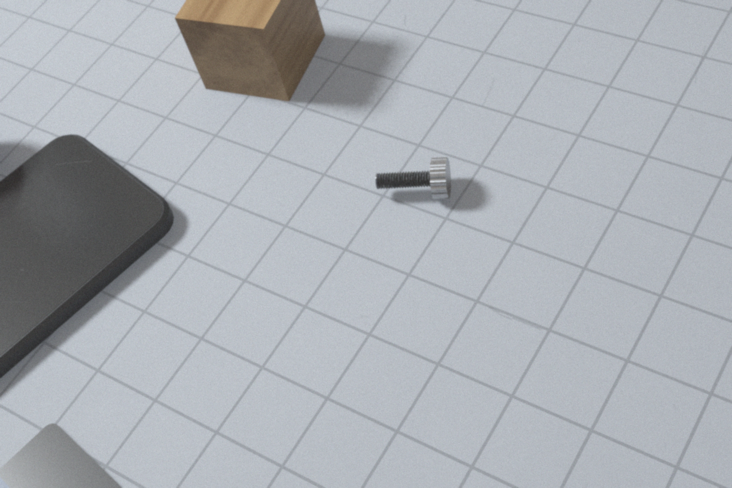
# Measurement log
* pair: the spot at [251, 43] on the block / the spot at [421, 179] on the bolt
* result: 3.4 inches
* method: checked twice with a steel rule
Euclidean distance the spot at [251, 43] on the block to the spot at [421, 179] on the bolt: 3.4 inches
